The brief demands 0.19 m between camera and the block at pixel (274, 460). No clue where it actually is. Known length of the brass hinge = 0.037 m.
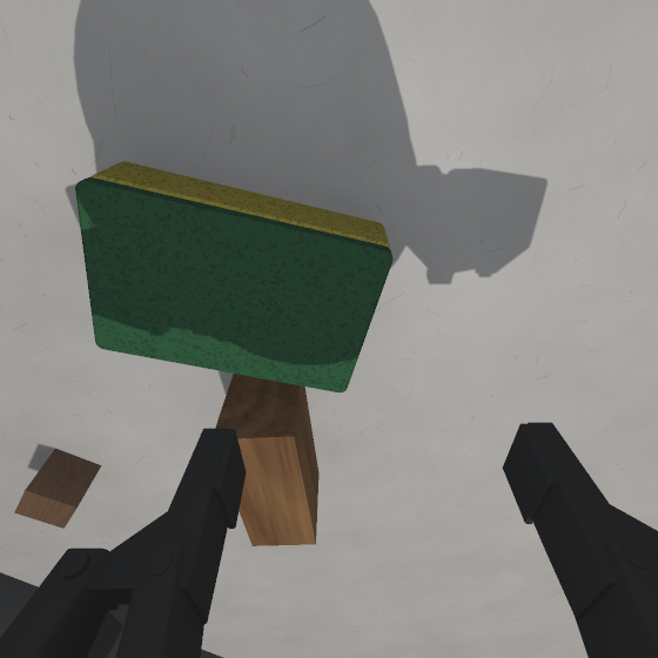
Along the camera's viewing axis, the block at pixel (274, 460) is 0.156 m out.
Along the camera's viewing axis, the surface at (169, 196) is 0.113 m out.
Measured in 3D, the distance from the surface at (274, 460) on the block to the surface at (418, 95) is 0.138 m.
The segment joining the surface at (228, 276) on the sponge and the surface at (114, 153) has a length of 0.058 m.
